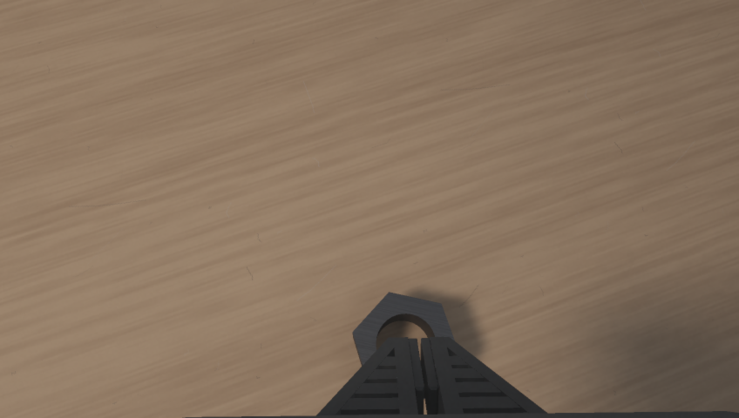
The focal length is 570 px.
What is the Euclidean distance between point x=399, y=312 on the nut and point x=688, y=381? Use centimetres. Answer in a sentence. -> Measured point to point, point x=399, y=312 on the nut and point x=688, y=381 are 13 cm apart.
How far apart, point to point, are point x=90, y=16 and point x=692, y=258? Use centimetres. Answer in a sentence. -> The distance from point x=90, y=16 to point x=692, y=258 is 32.6 cm.
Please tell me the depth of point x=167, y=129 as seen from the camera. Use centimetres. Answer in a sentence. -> The distance from the camera to point x=167, y=129 is 28.3 cm.
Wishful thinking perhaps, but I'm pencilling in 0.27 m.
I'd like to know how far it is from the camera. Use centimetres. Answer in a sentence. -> Along the camera's viewing axis, point x=167, y=129 is 28.3 cm out.
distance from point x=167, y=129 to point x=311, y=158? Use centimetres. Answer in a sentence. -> Going straight from point x=167, y=129 to point x=311, y=158 covers 7.3 cm.
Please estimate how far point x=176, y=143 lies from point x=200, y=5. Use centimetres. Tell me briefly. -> Straight-line distance, point x=176, y=143 to point x=200, y=5: 8.2 cm.
